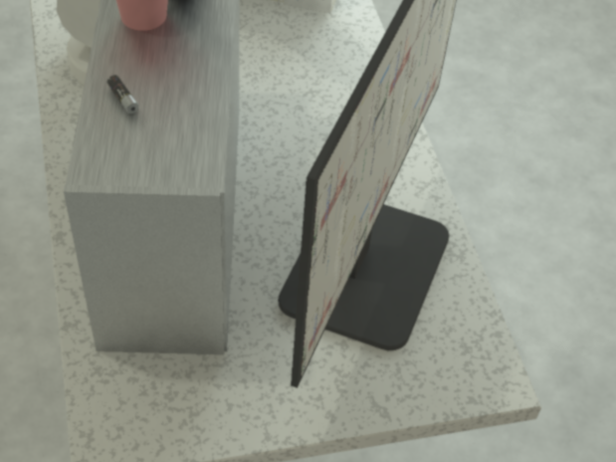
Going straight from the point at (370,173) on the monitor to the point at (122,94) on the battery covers 27 centimetres.
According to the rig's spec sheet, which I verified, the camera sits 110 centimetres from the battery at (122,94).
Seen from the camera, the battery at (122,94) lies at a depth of 110 centimetres.
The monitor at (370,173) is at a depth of 111 centimetres.
